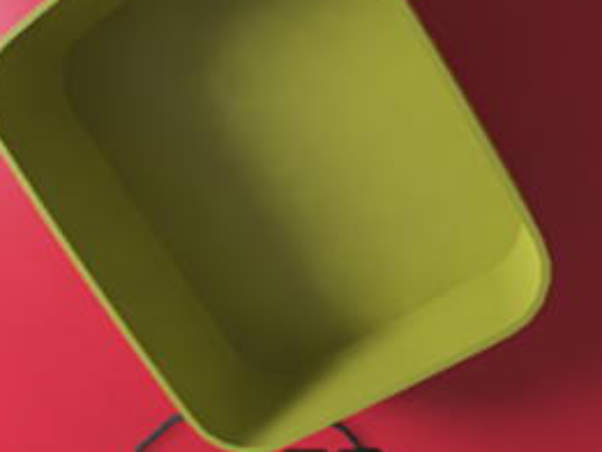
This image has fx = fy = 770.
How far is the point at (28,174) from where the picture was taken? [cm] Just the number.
21.9

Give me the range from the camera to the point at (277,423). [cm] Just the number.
24

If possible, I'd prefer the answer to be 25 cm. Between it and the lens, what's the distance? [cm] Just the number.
24

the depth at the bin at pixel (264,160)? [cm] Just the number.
25.7

